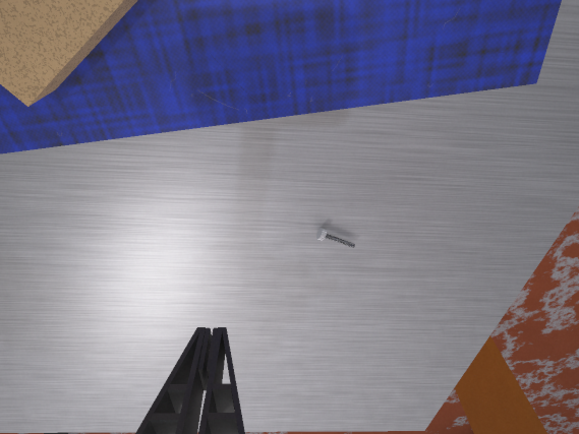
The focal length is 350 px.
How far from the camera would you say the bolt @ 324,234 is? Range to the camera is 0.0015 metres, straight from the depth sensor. 0.0015 metres can't be right. It looks like about 0.21 metres.
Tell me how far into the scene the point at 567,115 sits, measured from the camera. 0.18 metres.
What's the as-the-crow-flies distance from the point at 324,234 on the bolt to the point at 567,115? 0.14 metres.
